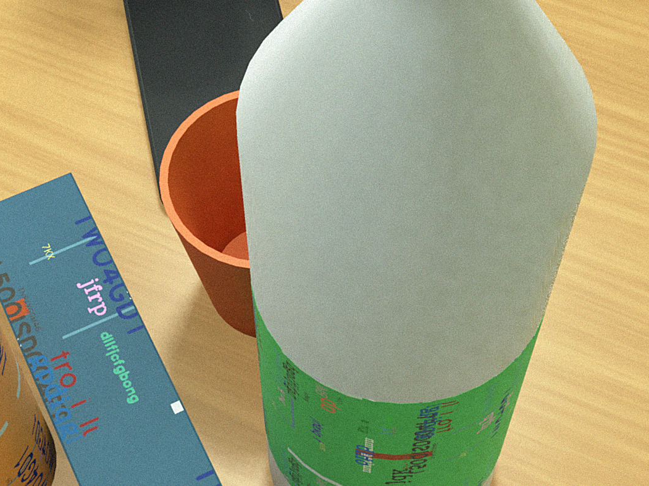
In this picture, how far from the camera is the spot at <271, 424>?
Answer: 0.468 m
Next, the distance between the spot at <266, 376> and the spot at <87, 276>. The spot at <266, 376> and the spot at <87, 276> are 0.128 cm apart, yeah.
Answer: Roughly 0.128 m. The 0.128 cm figure must have the wrong number or unit.
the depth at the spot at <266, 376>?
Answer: 0.435 m
